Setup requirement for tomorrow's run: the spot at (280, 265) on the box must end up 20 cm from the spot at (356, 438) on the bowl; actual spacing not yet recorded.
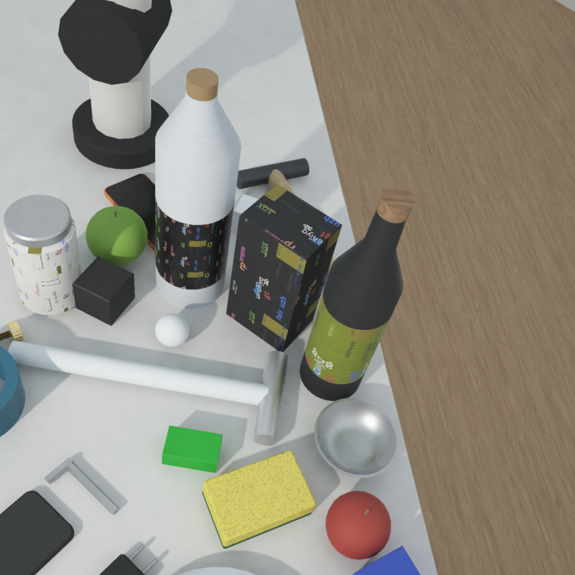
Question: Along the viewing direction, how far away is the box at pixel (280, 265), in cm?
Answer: 73.7

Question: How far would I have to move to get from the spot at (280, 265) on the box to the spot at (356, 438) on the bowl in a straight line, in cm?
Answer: 21.9

